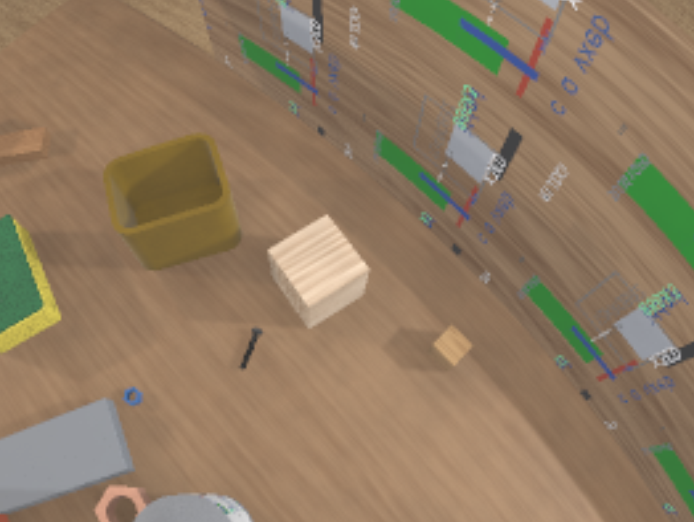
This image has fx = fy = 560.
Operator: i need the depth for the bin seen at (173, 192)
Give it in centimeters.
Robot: 47.3
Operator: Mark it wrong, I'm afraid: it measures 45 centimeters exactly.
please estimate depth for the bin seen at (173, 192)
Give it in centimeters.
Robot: 45
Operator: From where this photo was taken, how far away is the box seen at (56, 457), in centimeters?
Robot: 34.2
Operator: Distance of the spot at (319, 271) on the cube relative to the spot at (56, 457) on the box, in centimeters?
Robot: 23.2
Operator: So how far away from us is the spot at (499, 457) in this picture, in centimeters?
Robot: 38.9
